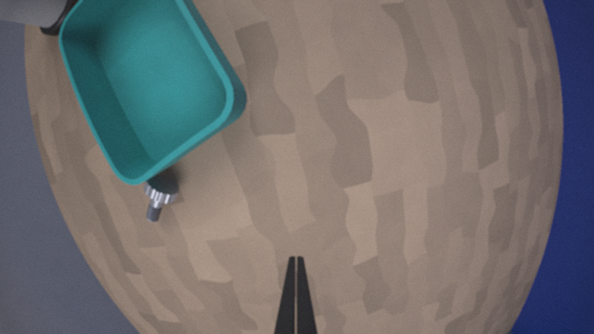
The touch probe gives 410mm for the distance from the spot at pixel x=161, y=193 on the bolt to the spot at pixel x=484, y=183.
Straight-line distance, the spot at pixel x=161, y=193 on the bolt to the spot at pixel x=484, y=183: 410mm.
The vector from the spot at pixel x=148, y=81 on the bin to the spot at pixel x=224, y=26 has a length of 100mm.
